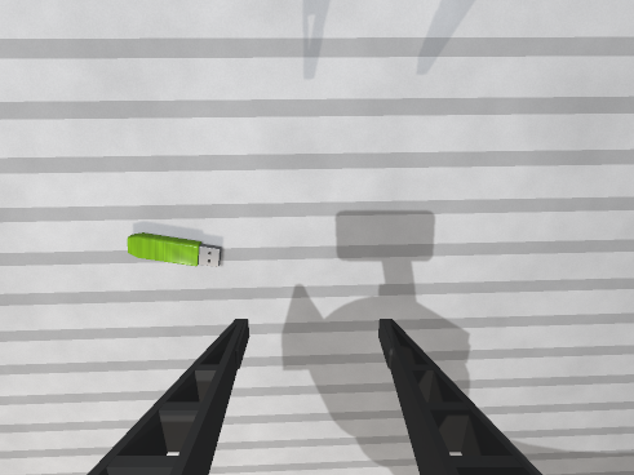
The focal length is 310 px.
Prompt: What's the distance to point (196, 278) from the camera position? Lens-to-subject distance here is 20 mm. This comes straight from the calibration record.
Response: It looks closer to 19.6 centimetres, so I'd double-check that 20 mm.

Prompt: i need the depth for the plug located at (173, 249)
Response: 18 centimetres.

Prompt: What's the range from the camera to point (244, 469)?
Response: 26.1 centimetres.

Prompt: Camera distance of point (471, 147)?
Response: 17.6 centimetres.

